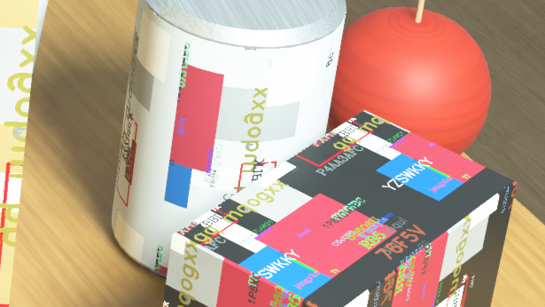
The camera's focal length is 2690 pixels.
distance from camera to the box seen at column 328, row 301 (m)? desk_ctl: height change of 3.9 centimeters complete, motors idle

~0.856 m

